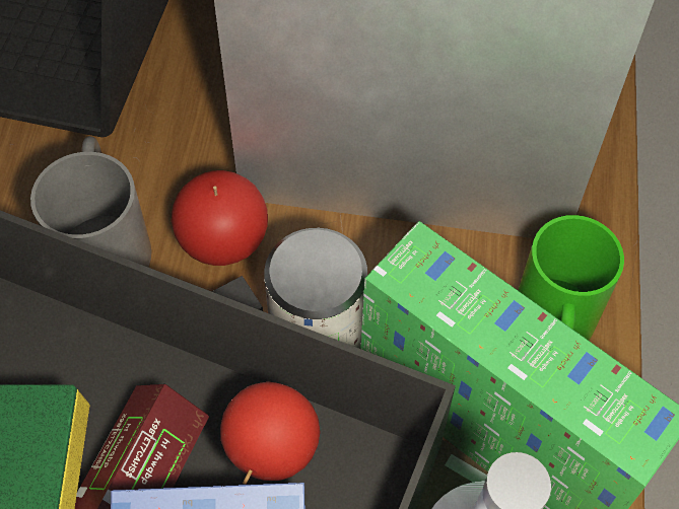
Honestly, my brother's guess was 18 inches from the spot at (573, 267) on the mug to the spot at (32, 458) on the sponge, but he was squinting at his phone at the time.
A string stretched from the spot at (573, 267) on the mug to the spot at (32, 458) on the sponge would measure 17 inches.
